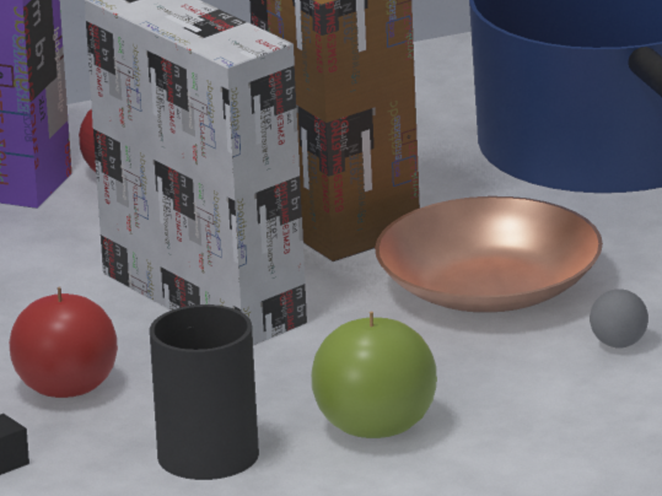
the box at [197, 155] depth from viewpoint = 3.54 m
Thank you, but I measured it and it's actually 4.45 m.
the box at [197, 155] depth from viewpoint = 4.45 m
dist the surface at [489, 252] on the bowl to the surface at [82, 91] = 2.65 m
